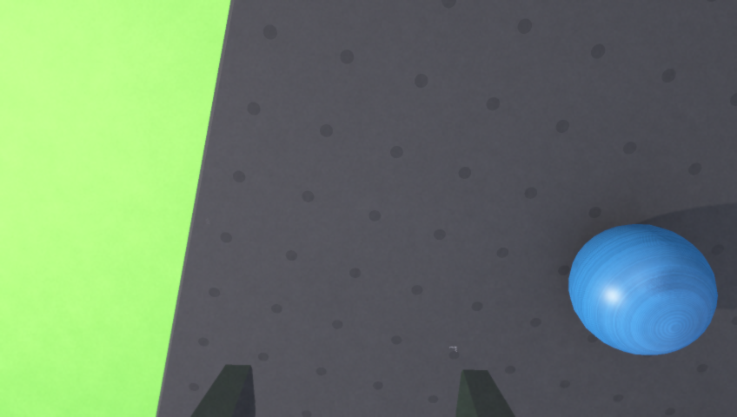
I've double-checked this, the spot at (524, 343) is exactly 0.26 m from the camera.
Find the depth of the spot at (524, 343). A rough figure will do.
0.26 m

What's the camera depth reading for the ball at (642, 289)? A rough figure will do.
about 0.19 m

